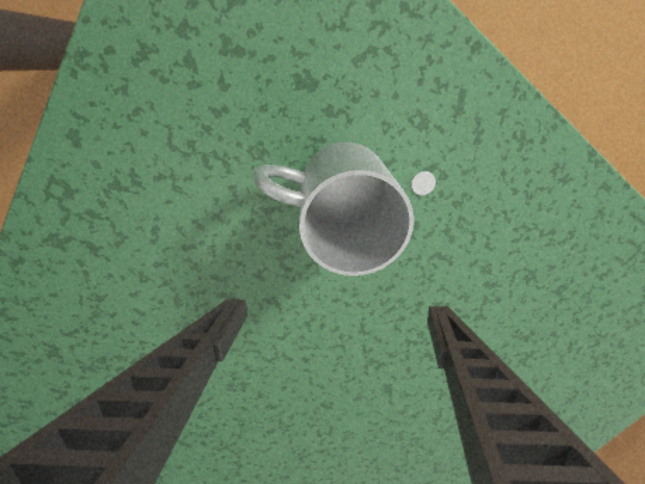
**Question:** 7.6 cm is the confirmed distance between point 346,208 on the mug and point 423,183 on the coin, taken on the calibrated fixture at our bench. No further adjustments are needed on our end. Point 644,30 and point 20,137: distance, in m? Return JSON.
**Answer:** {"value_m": 1.753}

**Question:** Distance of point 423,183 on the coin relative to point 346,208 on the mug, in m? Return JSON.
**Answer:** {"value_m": 0.076}

